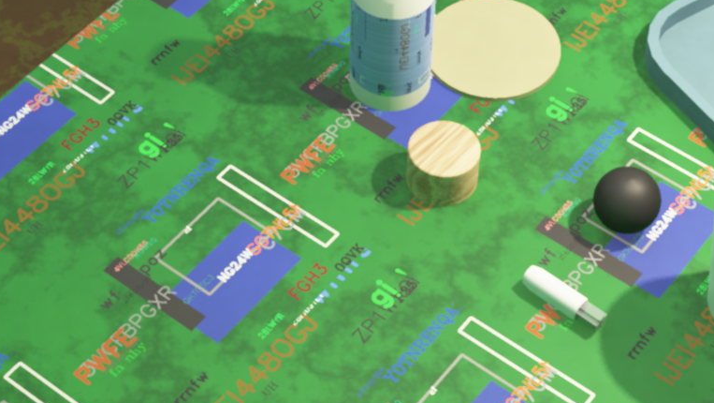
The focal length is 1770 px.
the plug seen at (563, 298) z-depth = 107.6 centimeters.
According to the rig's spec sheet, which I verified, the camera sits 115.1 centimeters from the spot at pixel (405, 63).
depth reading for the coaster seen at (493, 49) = 121.7 centimeters.
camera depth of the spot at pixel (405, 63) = 115.1 centimeters.
